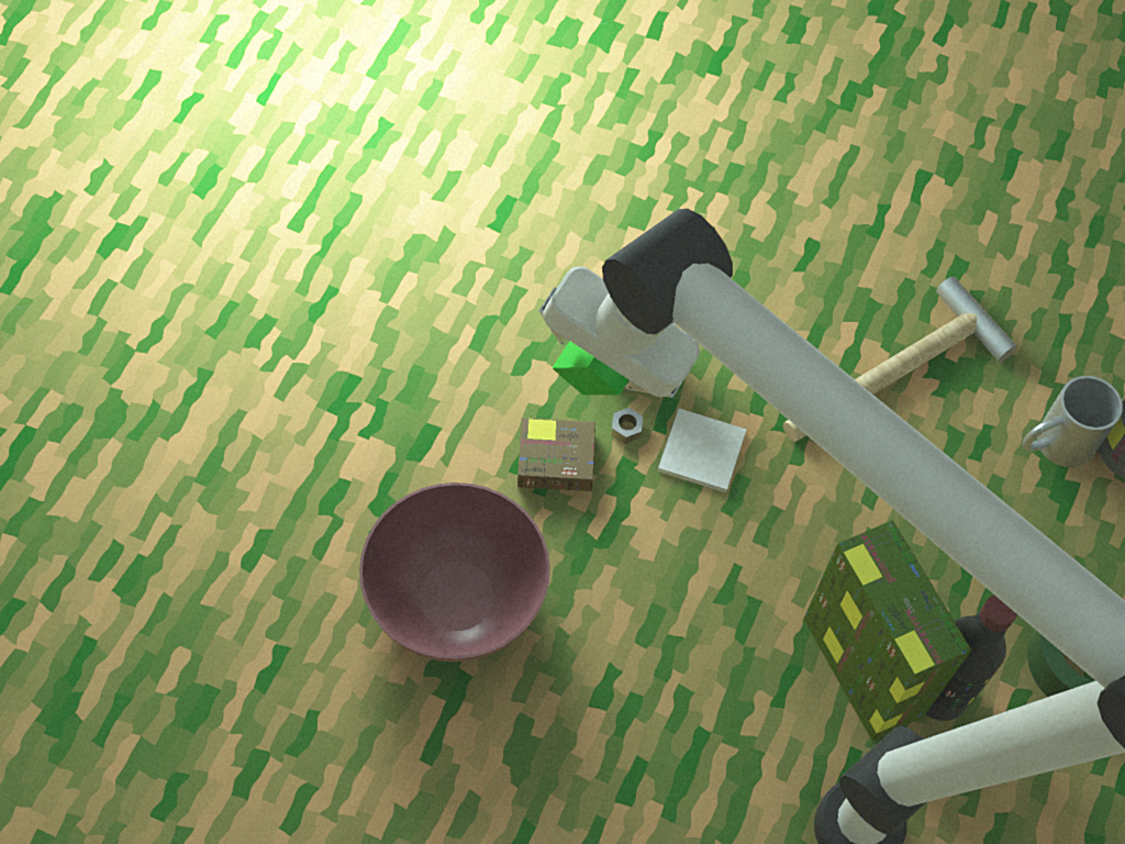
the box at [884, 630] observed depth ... 1.55 m
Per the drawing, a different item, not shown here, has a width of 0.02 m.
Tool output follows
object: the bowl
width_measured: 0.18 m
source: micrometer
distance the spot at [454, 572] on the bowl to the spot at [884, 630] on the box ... 0.45 m
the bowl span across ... 0.18 m
